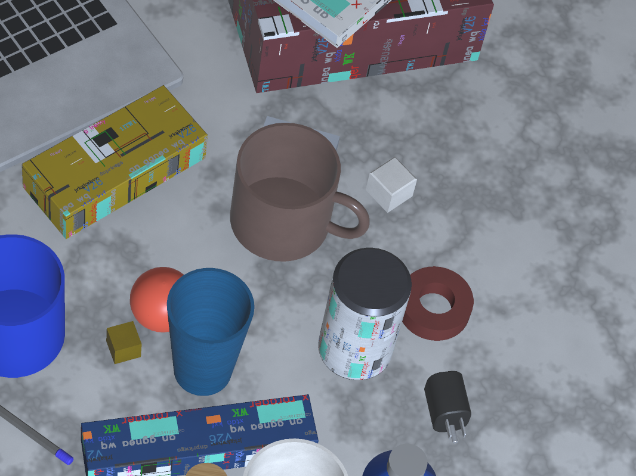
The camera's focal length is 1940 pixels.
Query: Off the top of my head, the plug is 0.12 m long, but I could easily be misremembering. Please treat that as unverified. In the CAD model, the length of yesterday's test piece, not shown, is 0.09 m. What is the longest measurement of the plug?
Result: 0.06 m
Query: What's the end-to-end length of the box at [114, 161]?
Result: 0.16 m
